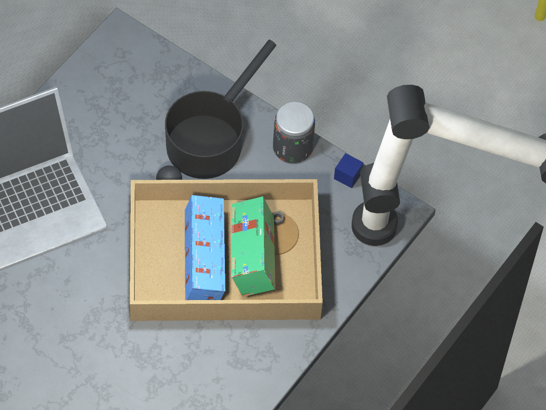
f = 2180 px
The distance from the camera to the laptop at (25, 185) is 4.73 meters.
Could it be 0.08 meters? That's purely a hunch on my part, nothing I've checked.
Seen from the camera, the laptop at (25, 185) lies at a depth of 4.73 meters.
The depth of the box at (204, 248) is 4.59 meters.
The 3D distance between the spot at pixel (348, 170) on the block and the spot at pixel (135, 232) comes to 0.48 meters.
